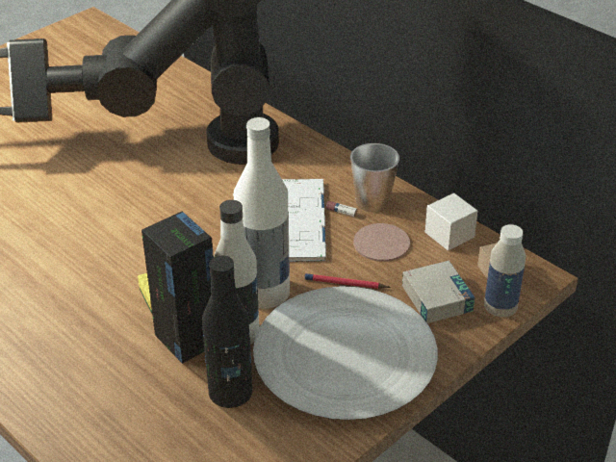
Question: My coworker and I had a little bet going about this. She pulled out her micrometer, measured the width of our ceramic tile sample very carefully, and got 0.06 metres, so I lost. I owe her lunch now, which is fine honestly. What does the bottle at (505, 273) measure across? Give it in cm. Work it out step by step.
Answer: Depth ≈ 155.0 cm
Endpoints: (488, 268), (523, 273)
Apparent span = √((523 - 488)² + (273 - 268)²) = 35 px
Focal length ≈ 1090 px
Real span = depth · apparent span / focal length = 155.0 · 35 / 1090 = 5.0 cm
